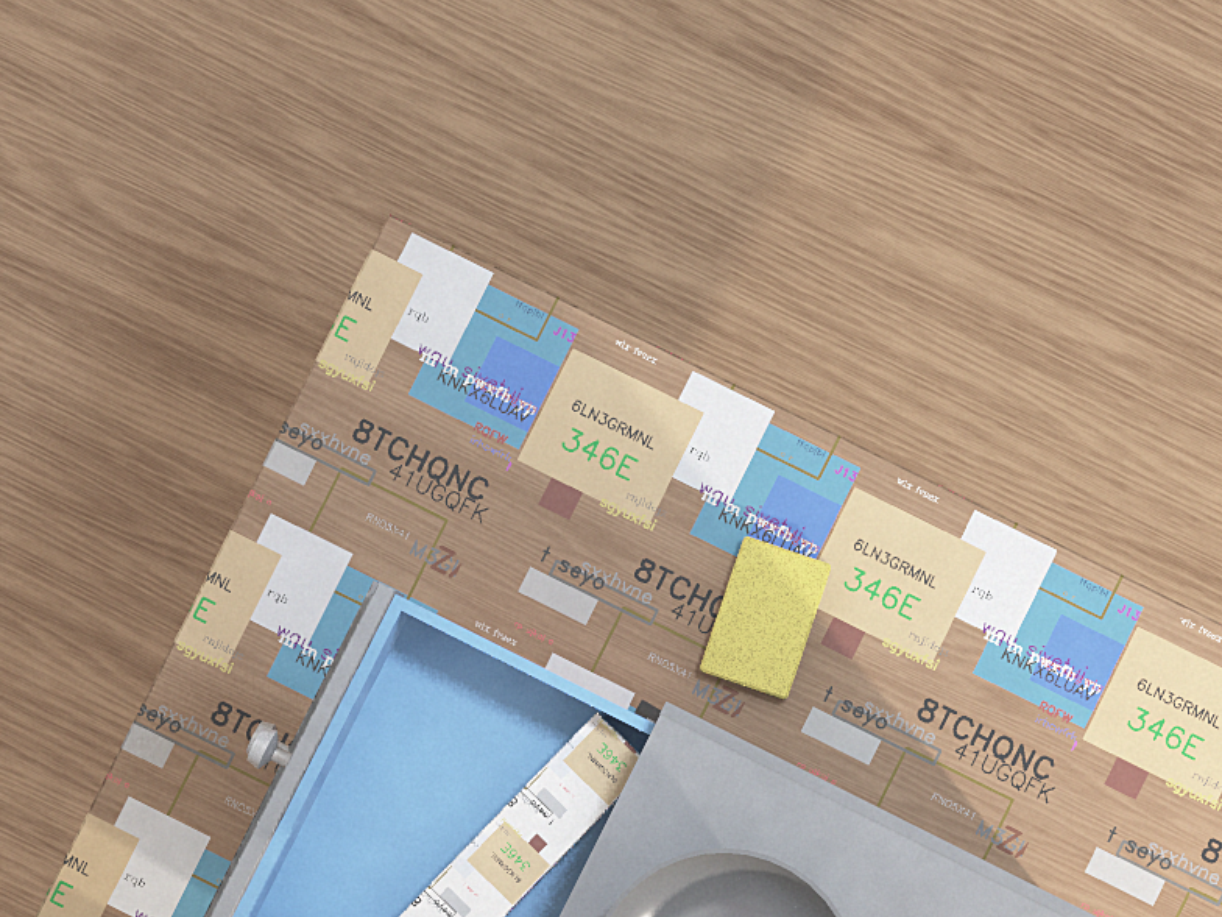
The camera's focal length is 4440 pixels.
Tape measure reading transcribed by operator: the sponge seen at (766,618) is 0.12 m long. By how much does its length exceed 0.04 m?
0.08 m.
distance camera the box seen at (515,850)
3.29 m.
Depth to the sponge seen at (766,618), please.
3.75 m.
